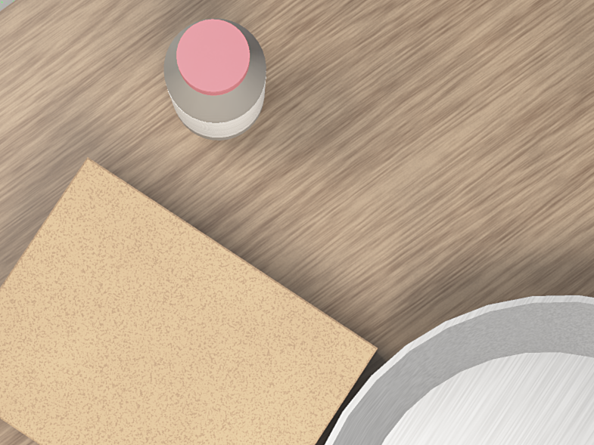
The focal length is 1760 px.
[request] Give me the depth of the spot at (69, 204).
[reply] Looks like 0.805 m.
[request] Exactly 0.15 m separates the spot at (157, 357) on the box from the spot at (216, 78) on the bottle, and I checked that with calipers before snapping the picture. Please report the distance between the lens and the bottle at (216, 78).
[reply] The camera is 0.715 m from the bottle at (216, 78).
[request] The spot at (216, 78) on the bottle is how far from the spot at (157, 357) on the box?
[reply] Straight line: 0.15 m.
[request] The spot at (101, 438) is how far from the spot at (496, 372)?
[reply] It comes to 0.191 m.
